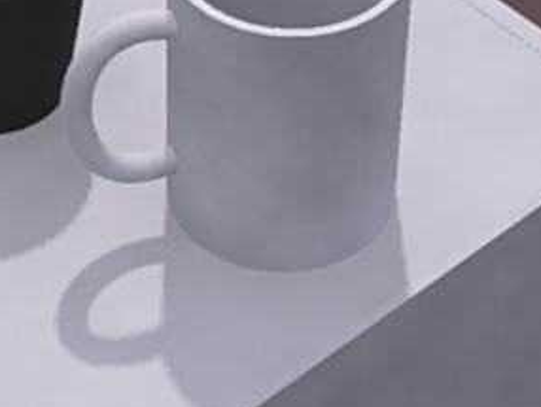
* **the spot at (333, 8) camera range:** 95.4 centimetres
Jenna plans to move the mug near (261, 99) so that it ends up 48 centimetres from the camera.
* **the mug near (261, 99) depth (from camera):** 88.8 centimetres
